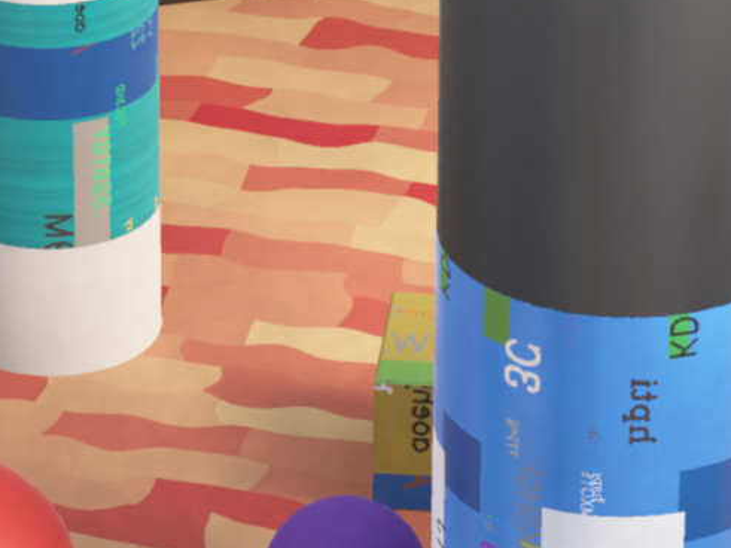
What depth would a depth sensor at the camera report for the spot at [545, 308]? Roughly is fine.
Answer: About 1.4 metres
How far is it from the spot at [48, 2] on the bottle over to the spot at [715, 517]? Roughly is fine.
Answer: About 0.3 metres
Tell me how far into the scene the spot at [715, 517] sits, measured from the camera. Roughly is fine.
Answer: About 1.5 metres
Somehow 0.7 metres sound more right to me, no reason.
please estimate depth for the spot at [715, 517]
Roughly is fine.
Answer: About 1.5 metres
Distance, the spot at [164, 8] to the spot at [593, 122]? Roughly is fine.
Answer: About 0.5 metres
